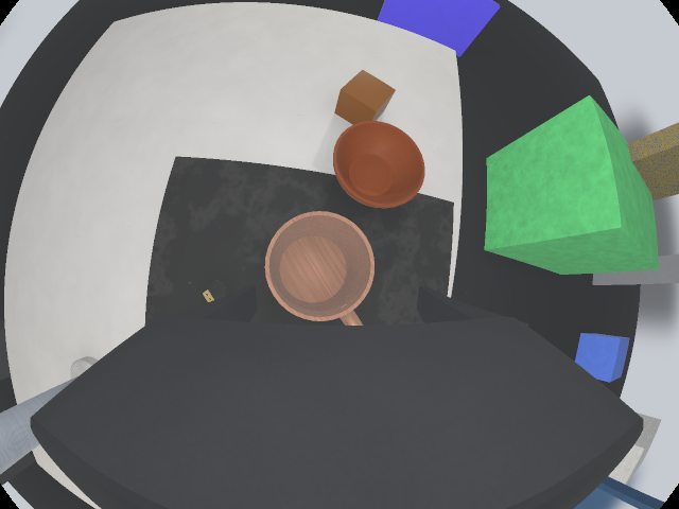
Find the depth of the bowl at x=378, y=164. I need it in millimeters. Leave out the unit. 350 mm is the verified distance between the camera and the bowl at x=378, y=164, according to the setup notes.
350
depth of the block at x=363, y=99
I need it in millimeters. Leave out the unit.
301
